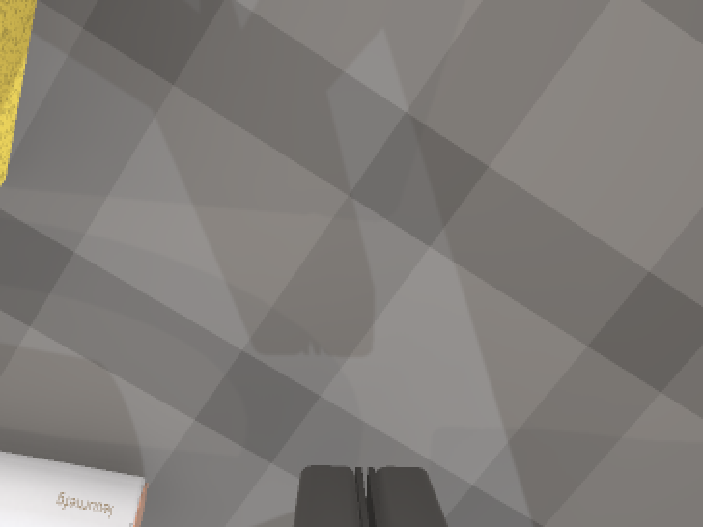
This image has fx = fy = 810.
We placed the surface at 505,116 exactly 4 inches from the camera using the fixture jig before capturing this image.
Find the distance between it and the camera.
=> 4 inches
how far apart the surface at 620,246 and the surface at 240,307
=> roughly 2 inches
